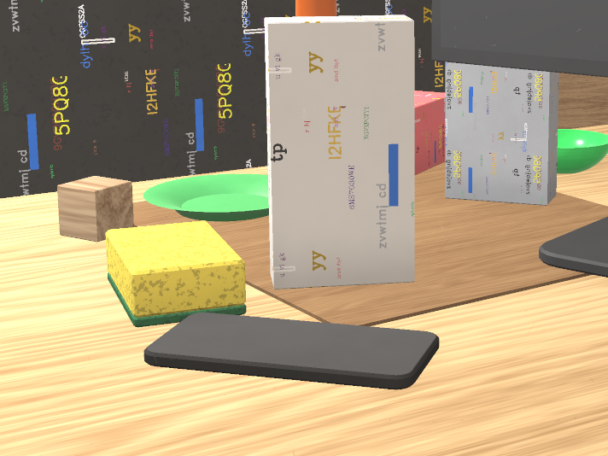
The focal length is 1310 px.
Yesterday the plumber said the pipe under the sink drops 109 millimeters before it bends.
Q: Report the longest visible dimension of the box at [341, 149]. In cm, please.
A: About 18.2 centimetres.
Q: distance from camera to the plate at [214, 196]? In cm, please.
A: About 113 centimetres.
